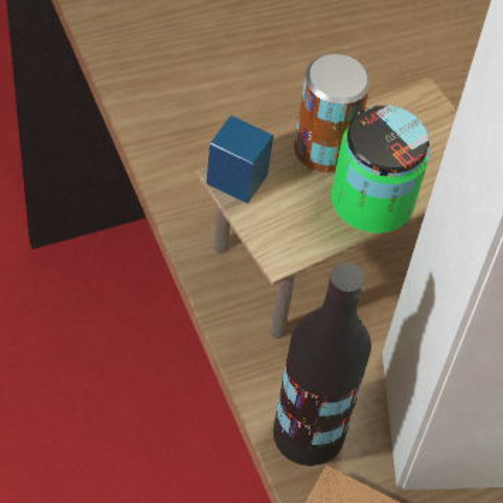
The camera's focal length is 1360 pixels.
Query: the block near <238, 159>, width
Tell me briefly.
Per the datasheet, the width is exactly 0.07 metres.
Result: The answer is 0.07 metres.
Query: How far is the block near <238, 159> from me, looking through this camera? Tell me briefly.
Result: It's 1.39 metres away.
